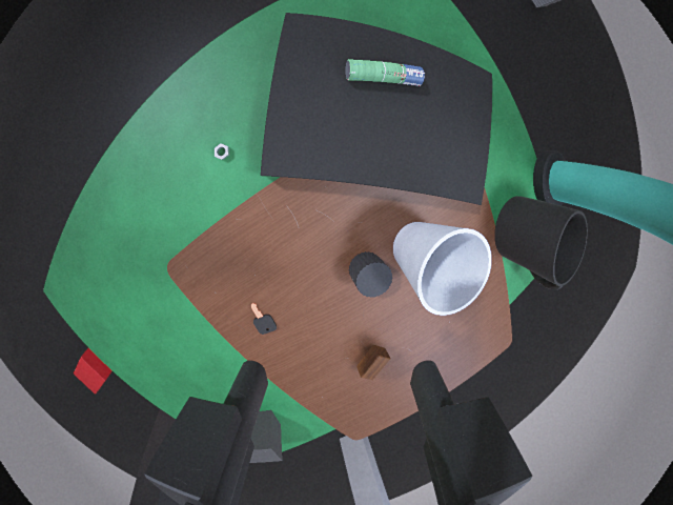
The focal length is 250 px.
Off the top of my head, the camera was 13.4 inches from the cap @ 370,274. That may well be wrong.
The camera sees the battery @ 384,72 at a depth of 6.2 inches.
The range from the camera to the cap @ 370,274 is 8.8 inches.
